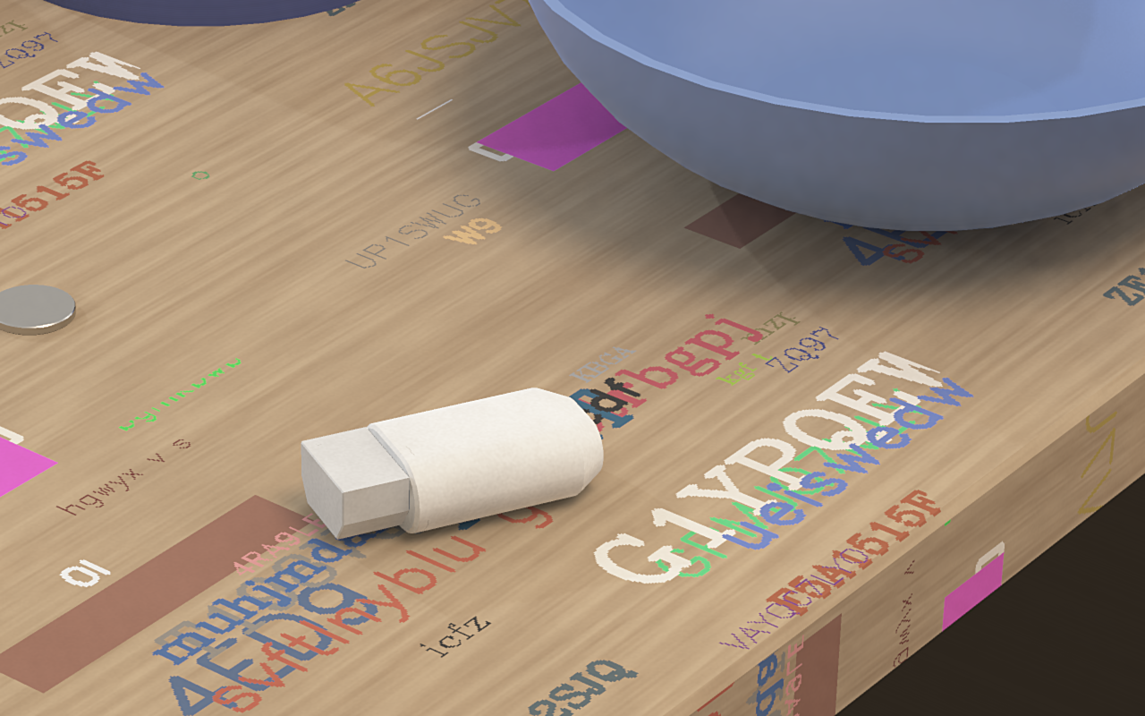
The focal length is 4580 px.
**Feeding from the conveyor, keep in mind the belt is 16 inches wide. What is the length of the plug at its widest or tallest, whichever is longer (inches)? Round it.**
2 inches

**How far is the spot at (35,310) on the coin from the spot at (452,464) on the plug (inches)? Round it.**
5 inches

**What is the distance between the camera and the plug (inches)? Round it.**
34 inches

